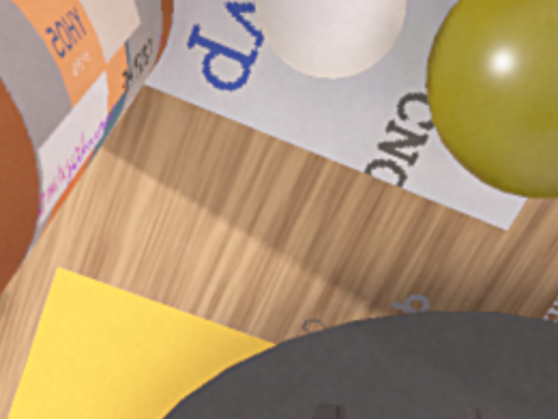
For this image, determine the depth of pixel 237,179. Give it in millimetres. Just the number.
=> 243
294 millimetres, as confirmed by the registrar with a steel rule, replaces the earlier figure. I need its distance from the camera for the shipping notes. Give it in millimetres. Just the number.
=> 294
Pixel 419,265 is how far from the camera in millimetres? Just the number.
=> 305
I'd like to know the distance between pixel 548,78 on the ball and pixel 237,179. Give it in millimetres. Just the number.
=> 127
